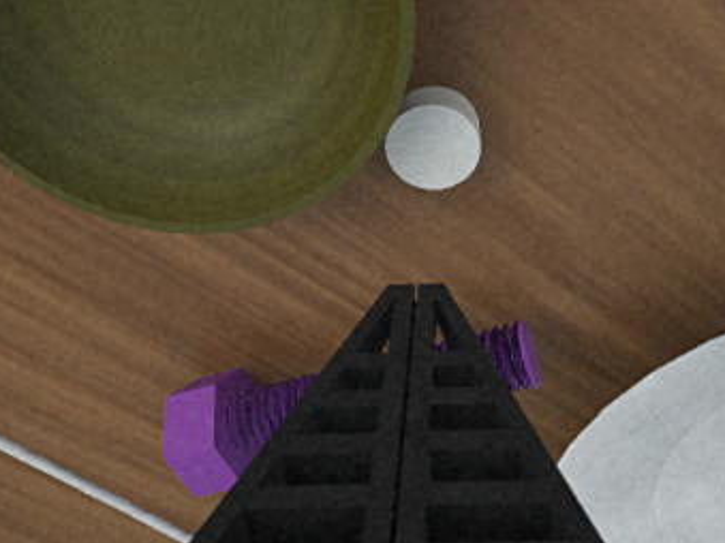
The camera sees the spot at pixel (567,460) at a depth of 22 centimetres.
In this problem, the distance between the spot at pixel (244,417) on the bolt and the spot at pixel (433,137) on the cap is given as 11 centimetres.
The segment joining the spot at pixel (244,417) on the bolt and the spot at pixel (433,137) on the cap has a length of 11 centimetres.
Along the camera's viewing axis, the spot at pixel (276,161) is 18 centimetres out.
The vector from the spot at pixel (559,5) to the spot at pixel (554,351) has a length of 11 centimetres.
